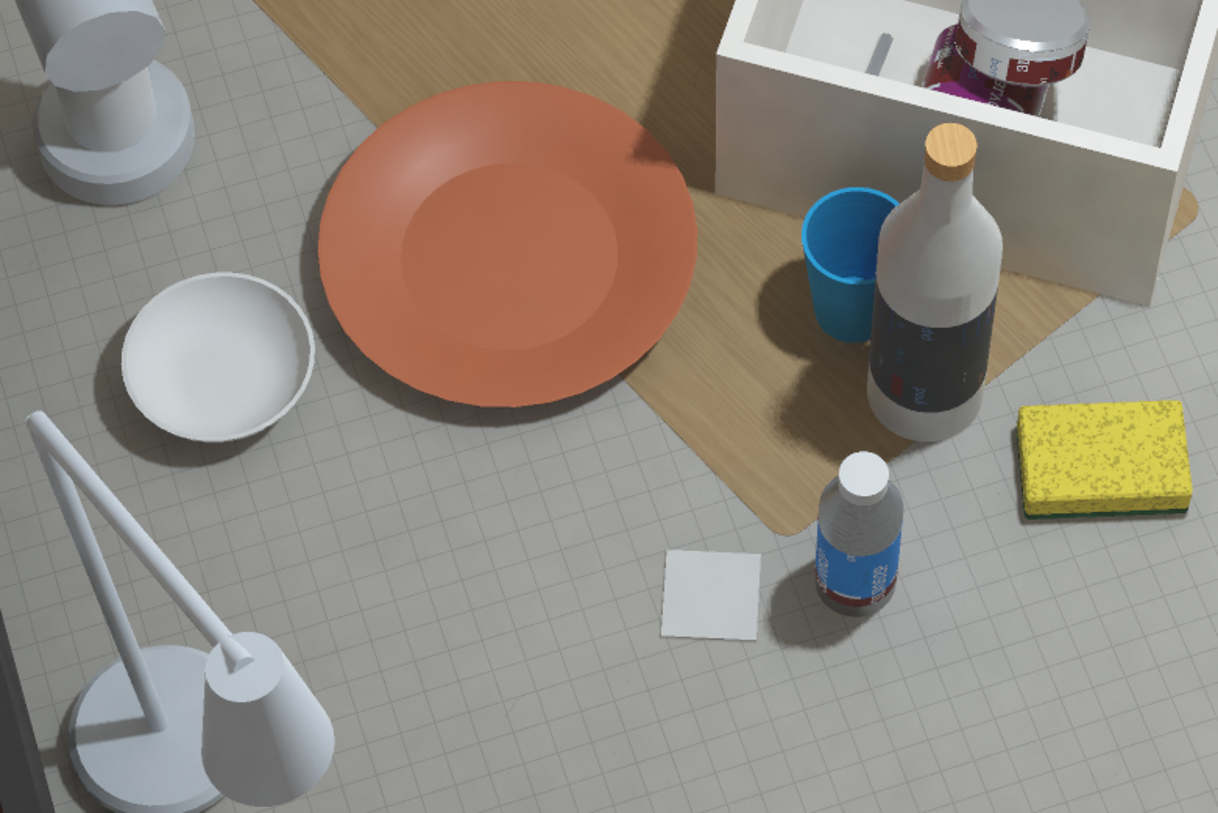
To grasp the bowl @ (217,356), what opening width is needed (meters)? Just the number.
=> 0.12
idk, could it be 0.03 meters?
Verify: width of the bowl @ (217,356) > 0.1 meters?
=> Yep.
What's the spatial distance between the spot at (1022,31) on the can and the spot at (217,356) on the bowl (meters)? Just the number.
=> 0.56
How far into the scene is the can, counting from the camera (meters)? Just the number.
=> 2.49
